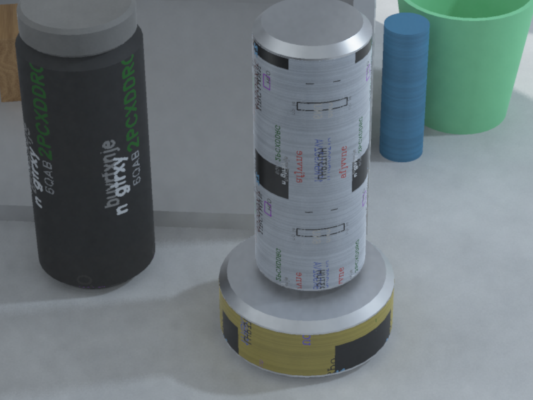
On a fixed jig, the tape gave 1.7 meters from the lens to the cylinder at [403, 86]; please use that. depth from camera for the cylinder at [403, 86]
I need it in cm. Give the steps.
Depth: about 170.0 cm (given)
There's nothing to calculate: the depth is 170.0 cm.
